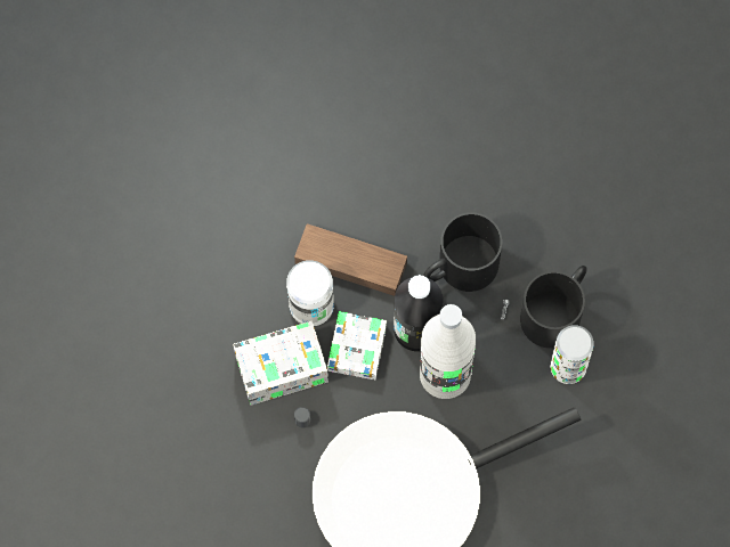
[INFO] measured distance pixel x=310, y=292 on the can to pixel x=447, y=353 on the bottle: 0.24 m.
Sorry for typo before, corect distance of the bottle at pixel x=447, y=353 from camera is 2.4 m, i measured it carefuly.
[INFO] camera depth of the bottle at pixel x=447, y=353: 2.4 m.
